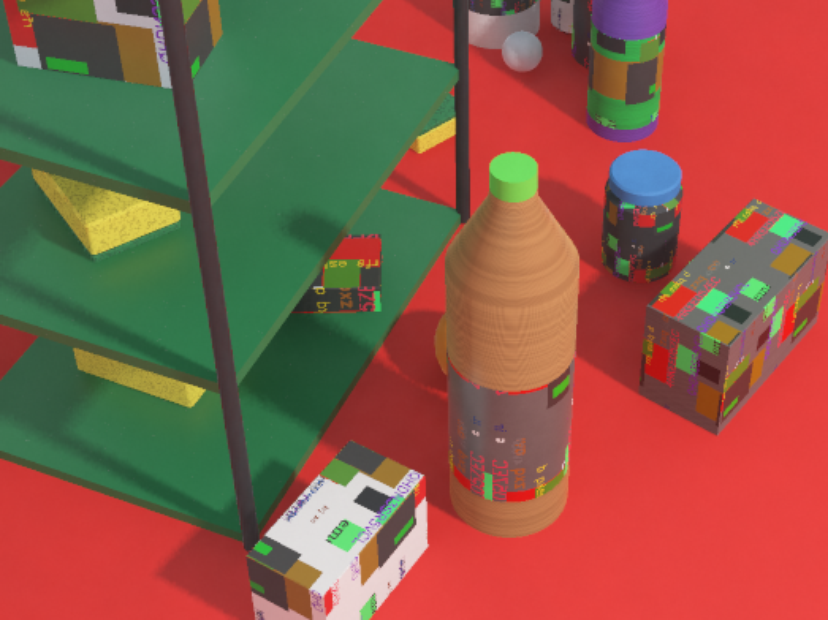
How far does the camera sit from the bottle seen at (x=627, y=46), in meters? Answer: 1.47 metres
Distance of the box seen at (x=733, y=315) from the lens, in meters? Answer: 1.23 metres
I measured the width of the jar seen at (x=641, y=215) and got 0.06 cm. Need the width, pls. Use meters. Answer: It looks closer to 0.06 metres, so I'd double-check that 0.06 cm.
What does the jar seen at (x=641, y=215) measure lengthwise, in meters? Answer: 0.11 metres
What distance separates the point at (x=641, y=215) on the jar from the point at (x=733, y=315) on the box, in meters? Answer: 0.15 metres
